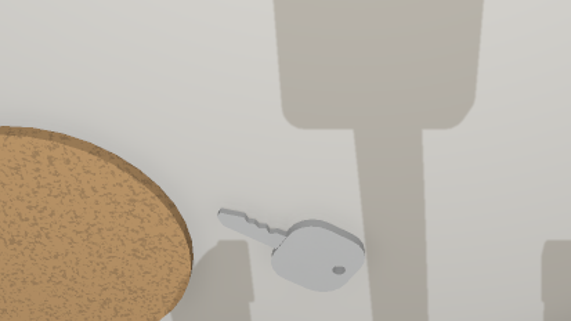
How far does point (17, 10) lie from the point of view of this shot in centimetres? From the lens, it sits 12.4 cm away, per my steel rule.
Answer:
12.4
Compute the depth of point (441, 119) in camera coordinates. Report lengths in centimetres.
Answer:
13.1
